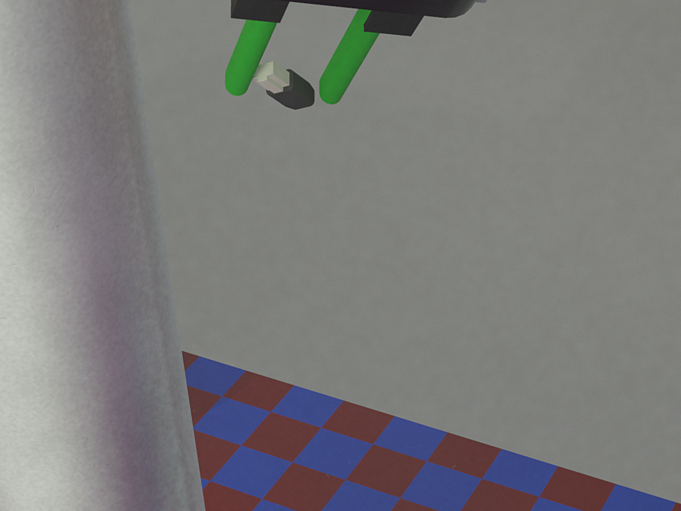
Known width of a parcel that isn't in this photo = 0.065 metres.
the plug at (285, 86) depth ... 0.715 metres
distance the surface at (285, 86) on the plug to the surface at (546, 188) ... 1.742 metres
